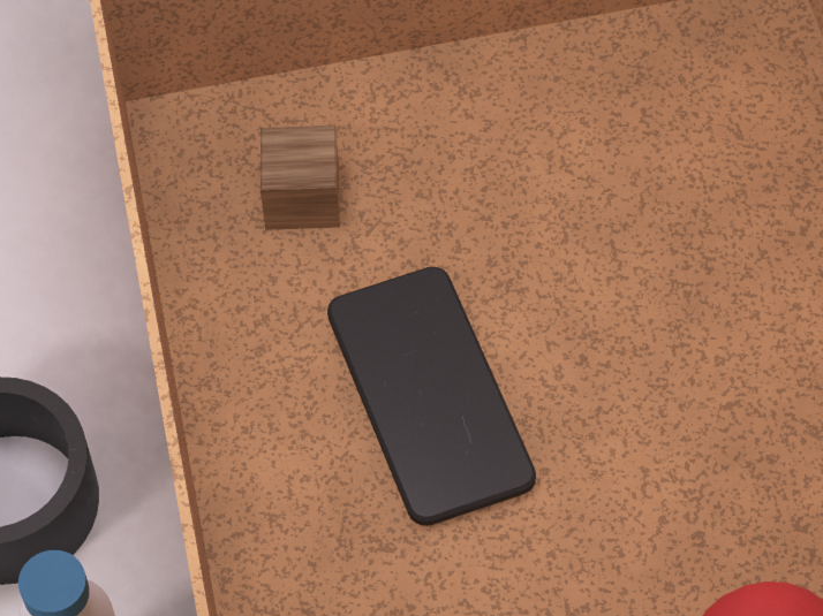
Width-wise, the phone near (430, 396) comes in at 0.07 m.
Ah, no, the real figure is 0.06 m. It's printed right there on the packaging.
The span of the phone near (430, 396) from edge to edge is 0.06 m.
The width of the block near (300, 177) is 0.04 m.
